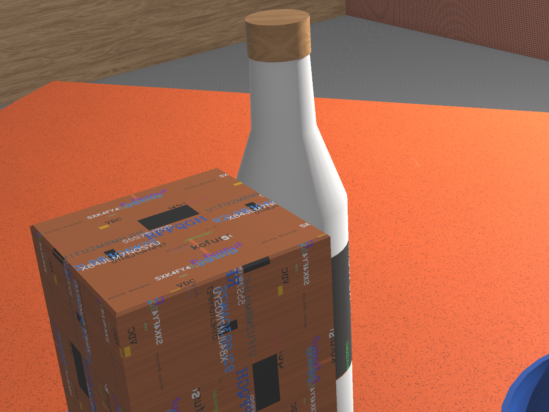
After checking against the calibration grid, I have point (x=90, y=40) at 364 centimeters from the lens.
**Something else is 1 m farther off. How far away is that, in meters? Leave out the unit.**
4.64

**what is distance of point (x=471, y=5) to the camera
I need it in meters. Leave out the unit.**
3.793

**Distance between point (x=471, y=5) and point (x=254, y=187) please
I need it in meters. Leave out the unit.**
3.587

